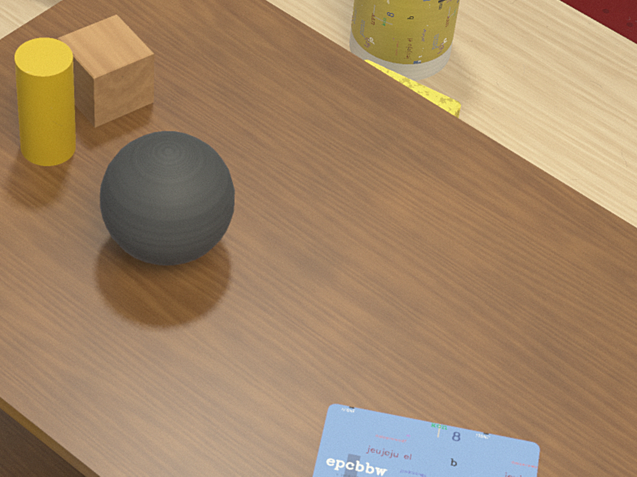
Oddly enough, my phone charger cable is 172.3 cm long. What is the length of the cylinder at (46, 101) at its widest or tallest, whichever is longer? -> 6 cm
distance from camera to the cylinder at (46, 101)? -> 74.7 cm
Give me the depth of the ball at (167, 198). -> 70.2 cm
